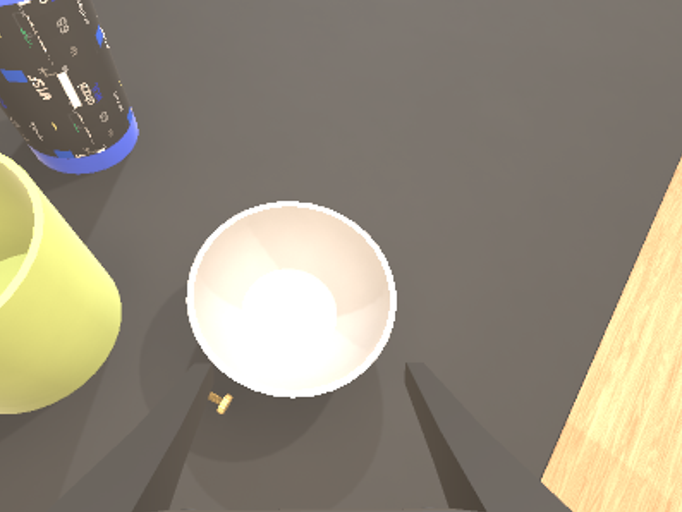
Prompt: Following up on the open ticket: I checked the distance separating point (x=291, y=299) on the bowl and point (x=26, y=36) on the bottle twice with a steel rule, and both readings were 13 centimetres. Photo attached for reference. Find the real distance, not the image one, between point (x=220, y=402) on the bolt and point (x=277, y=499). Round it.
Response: Between point (x=220, y=402) on the bolt and point (x=277, y=499), the distance is 4 centimetres.

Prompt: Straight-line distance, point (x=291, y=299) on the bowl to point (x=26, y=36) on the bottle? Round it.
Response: Going straight from point (x=291, y=299) on the bowl to point (x=26, y=36) on the bottle covers 13 centimetres.

